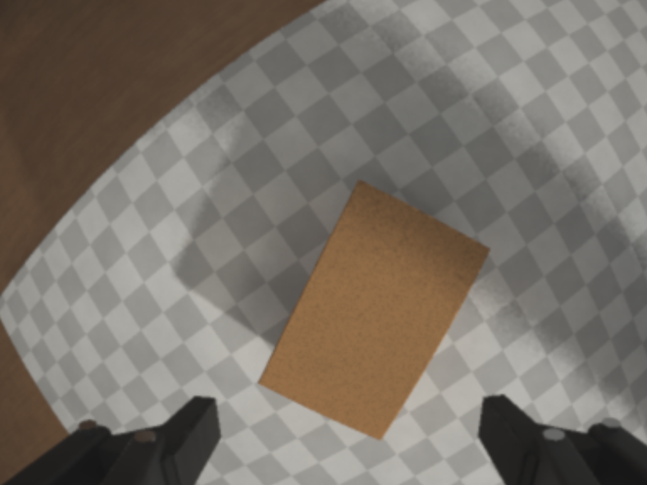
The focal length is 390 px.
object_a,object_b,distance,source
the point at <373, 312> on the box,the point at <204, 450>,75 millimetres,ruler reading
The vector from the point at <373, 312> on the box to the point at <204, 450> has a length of 75 millimetres.
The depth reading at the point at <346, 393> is 126 millimetres.
